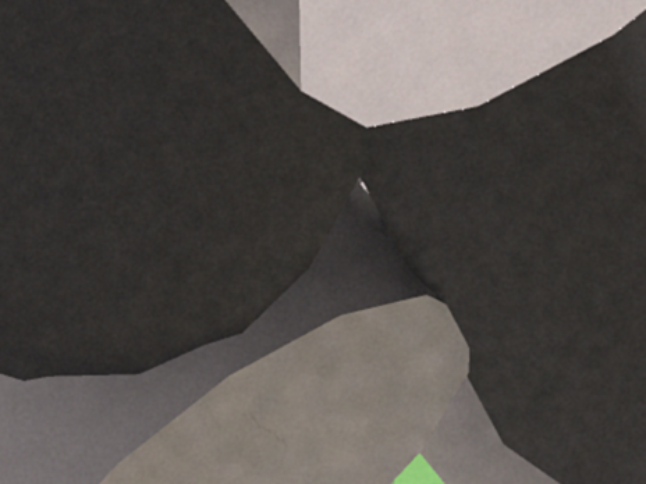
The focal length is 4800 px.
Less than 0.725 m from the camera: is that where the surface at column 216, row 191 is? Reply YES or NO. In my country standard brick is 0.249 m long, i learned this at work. YES
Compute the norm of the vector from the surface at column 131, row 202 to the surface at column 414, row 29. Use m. about 0.101 m
